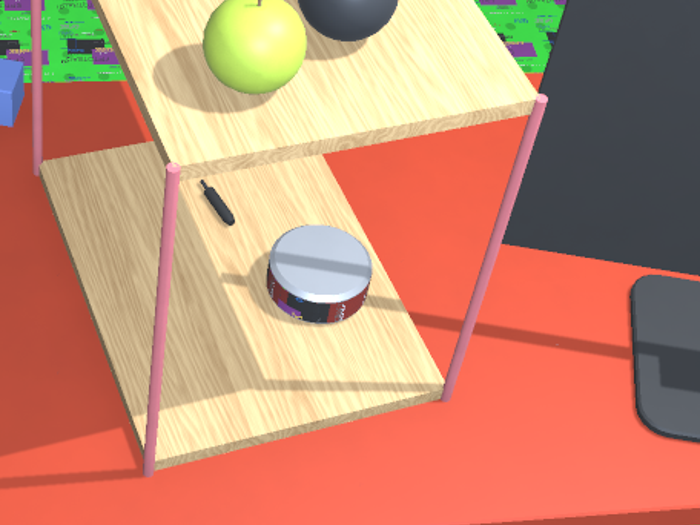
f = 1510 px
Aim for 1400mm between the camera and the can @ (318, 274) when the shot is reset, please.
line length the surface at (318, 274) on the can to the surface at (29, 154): 300mm
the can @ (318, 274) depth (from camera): 1219mm
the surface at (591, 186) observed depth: 1134mm
